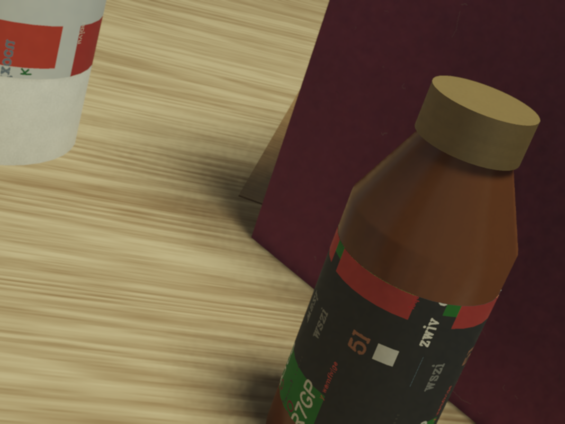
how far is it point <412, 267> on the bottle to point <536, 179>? roughly 8 centimetres
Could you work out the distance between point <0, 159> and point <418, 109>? roughly 17.8 centimetres
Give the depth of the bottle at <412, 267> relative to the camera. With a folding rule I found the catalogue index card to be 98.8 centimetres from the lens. roughly 23.2 centimetres
